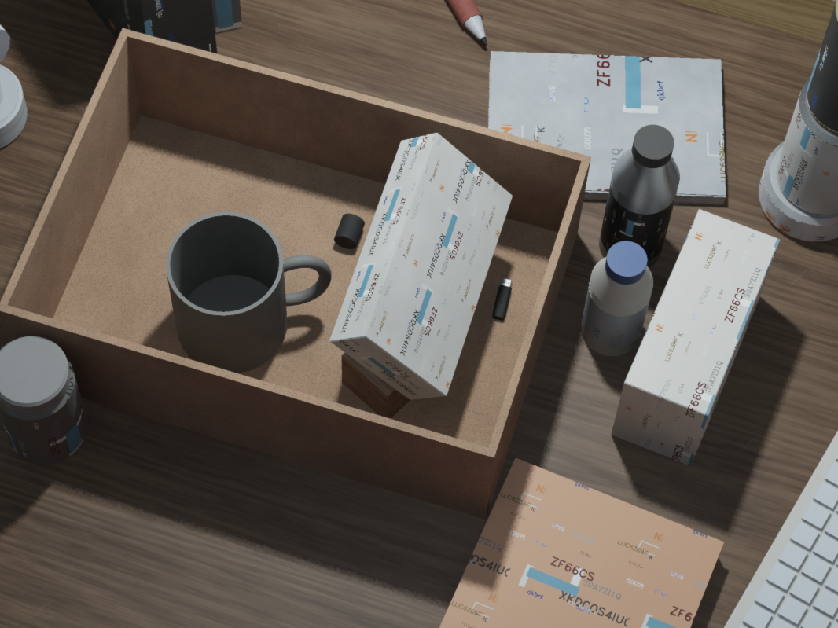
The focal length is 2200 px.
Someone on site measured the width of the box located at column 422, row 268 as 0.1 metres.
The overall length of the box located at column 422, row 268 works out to 0.2 metres.
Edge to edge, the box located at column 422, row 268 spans 0.1 metres.
